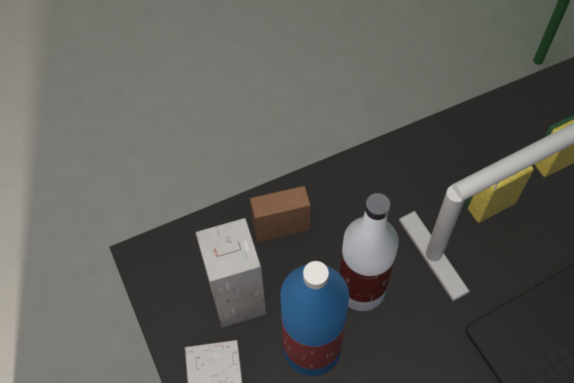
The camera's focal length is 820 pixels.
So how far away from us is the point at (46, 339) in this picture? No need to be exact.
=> 194 centimeters
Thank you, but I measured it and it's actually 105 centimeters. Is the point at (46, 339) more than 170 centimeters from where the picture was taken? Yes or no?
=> no
